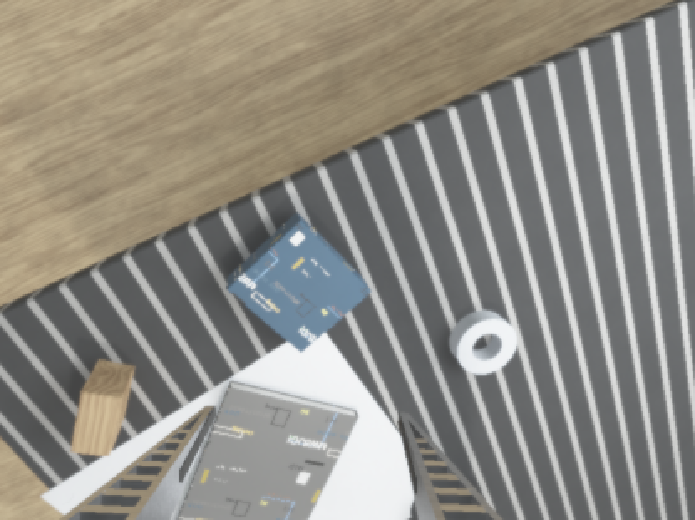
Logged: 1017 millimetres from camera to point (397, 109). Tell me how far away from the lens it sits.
1017 millimetres.
